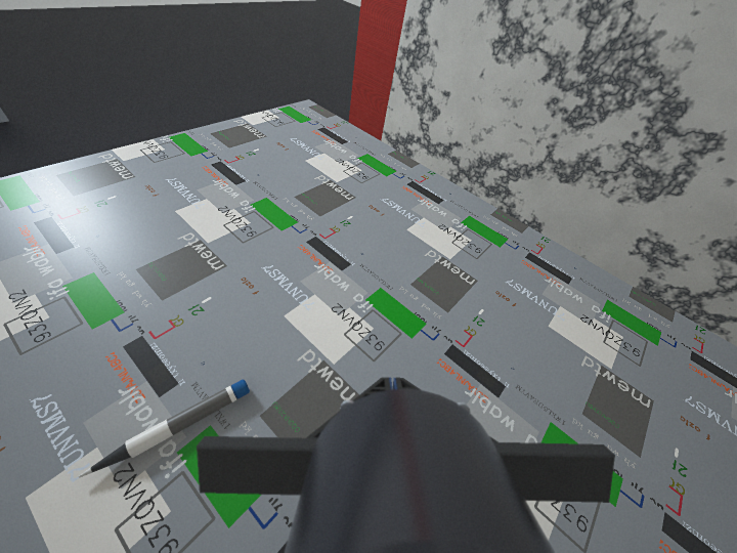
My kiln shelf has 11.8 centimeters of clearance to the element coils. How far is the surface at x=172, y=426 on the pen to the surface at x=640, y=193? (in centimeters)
64.5 centimeters
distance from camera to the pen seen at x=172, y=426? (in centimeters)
19 centimeters
